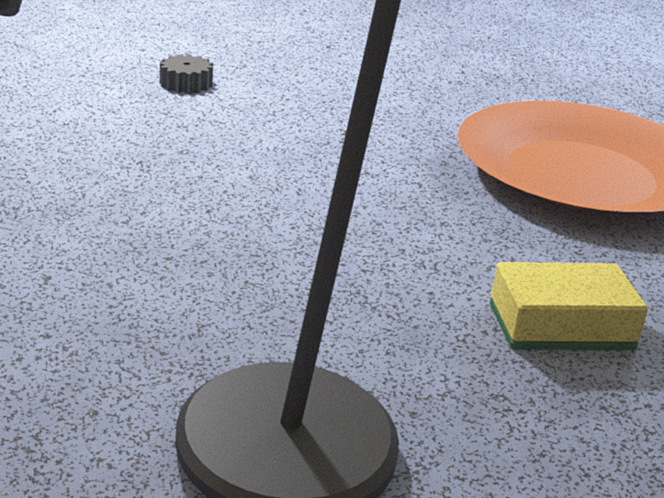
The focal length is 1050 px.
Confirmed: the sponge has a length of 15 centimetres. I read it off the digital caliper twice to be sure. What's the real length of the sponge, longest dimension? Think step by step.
Real size = 15.0 cm, as given
Answer: 15.0 cm
